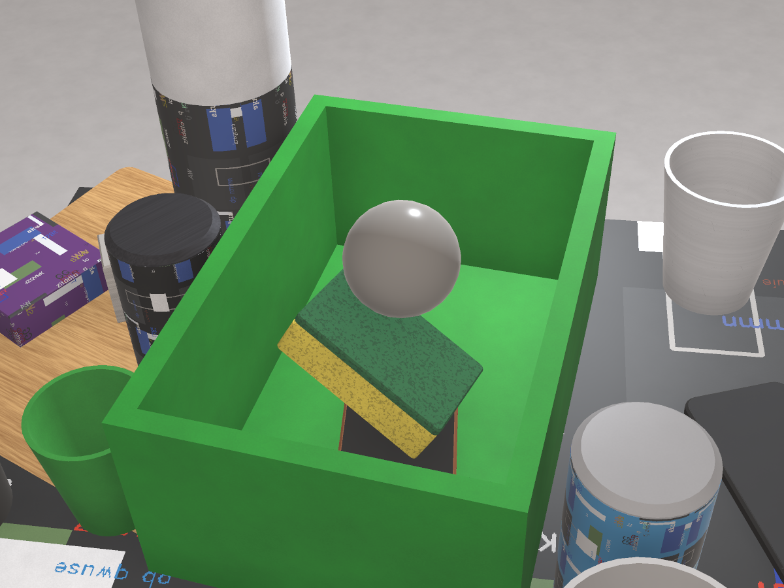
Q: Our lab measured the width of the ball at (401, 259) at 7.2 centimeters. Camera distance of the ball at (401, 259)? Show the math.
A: True span ~ 7.2 cm (your figure)
Edge pixels: (342, 259), (460, 259)
Apparent span = 460 - 342 = 118 px
Focal length ~ 1050 px
Distance = focal length * true span / apparent span = 1050 * 7.2 / 118 = 64.1 cm
